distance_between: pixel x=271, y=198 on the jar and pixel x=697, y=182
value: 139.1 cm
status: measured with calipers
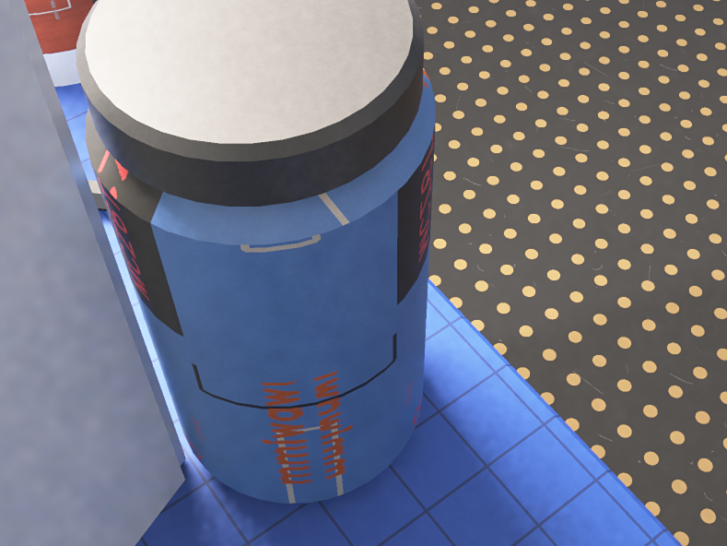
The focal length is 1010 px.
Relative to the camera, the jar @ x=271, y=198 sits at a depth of 17.5 cm.
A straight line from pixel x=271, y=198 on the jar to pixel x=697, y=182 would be 139.1 cm long.
